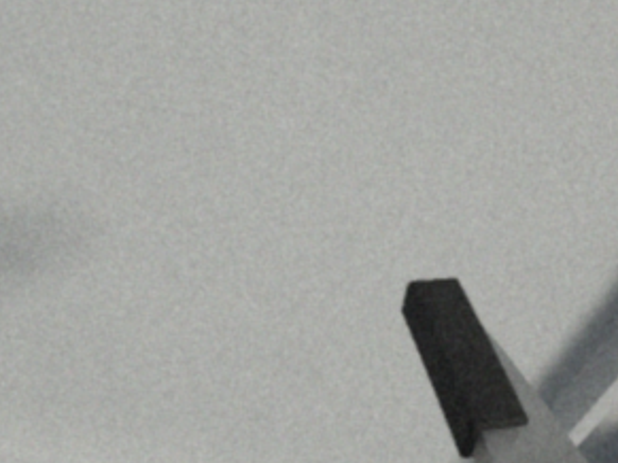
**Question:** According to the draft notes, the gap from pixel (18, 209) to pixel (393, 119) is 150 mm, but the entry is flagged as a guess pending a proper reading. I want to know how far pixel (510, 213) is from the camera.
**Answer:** 200 mm

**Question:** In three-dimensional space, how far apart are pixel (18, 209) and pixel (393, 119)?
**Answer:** 83 mm

